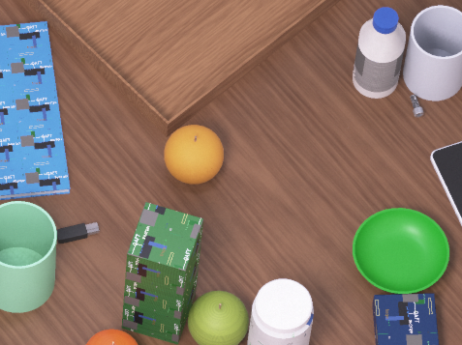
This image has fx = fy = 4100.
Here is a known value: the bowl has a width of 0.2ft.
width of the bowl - 0.2ft
